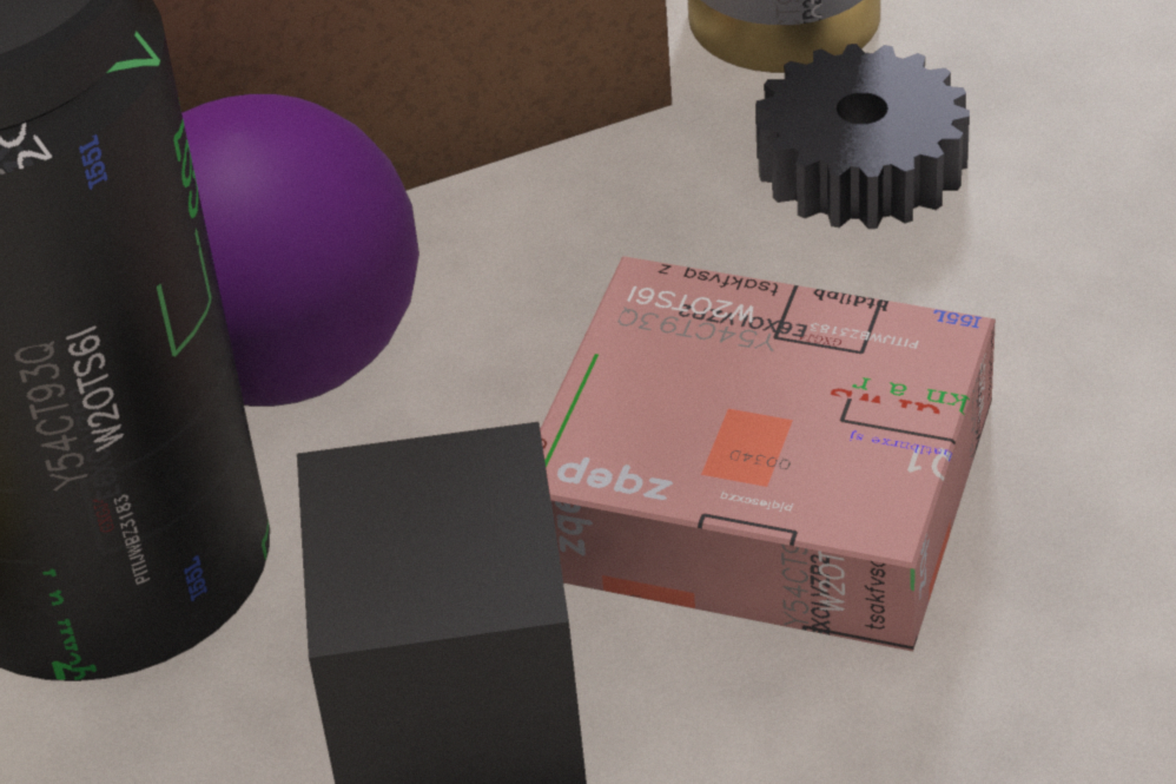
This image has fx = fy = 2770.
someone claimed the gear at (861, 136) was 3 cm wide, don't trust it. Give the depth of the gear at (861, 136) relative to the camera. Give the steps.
Physical size ≈ 5.0 cm
Opposite edges: (757, 136), (968, 136)
Size in the image = 968 − 757 = 211 px
Distance = focal length × physical size ÷ size in the image = 2770 × 5.0 ÷ 211 = 65.6 cm
